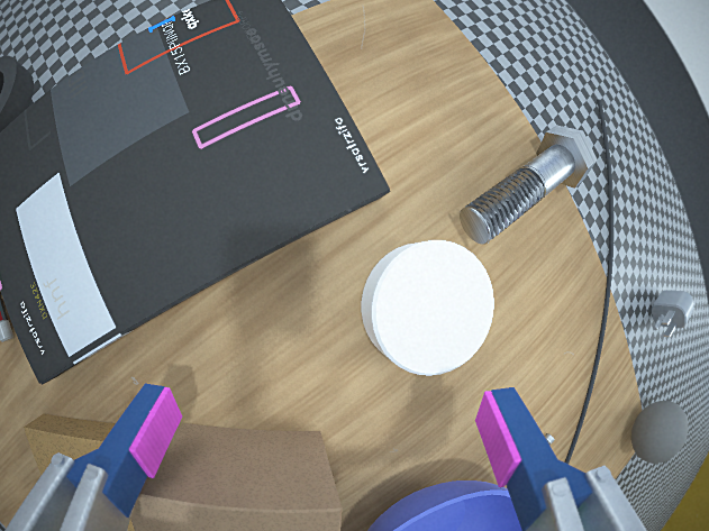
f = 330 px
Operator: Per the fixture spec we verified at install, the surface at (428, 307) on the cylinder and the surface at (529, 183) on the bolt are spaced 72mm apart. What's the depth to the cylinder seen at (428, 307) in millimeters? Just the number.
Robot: 122
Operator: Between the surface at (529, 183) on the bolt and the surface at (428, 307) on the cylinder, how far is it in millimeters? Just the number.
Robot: 72
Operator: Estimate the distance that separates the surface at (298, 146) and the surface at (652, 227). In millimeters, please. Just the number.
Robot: 267
